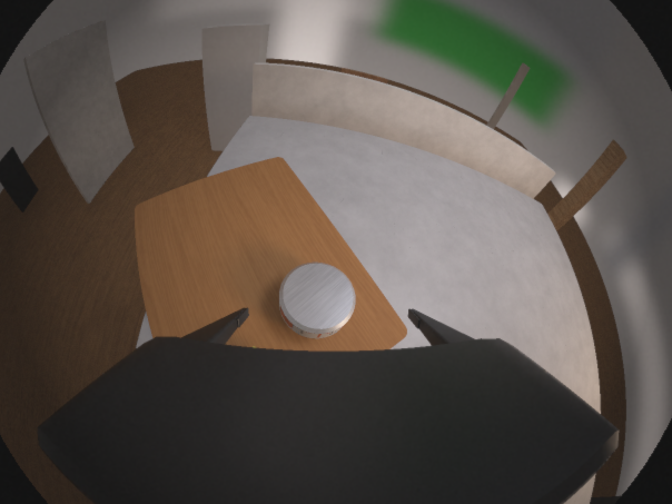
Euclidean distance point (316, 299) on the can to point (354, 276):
0.08 m
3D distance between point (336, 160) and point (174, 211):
0.32 m
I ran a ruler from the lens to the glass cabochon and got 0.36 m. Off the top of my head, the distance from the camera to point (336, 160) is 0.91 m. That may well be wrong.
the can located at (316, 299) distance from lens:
0.25 m
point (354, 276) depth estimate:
0.31 m
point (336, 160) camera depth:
0.45 m
